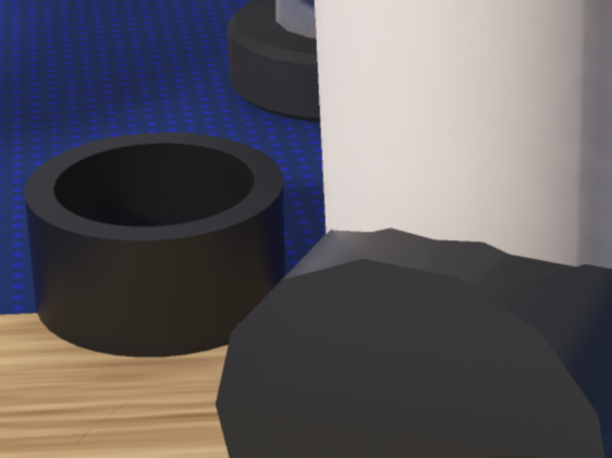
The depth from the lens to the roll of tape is 59.9 cm.
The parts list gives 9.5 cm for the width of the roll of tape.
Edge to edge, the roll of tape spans 9.5 cm.
